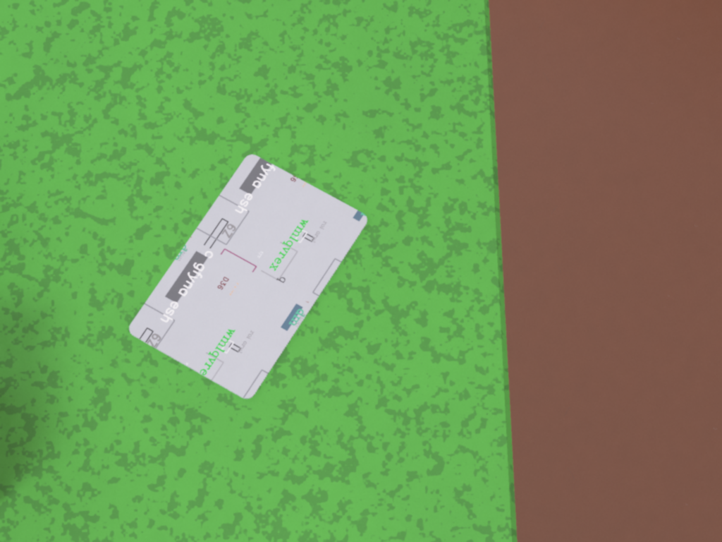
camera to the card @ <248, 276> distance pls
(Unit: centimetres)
About 79.5 cm

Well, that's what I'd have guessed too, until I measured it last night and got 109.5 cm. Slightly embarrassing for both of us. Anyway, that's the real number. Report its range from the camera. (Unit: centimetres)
109.5 cm

